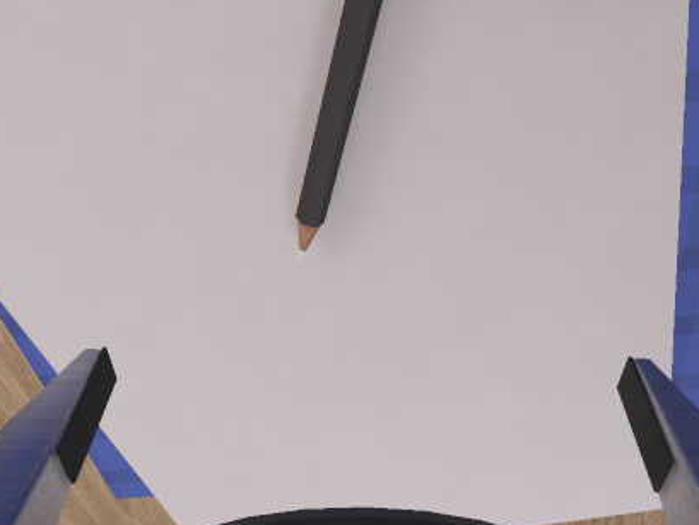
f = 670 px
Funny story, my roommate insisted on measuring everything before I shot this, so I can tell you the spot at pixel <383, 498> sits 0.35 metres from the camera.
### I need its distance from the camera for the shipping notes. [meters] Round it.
0.35 metres

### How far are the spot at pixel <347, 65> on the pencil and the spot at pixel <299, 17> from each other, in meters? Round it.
0.02 metres

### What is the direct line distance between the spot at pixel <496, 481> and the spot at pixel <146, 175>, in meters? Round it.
0.23 metres

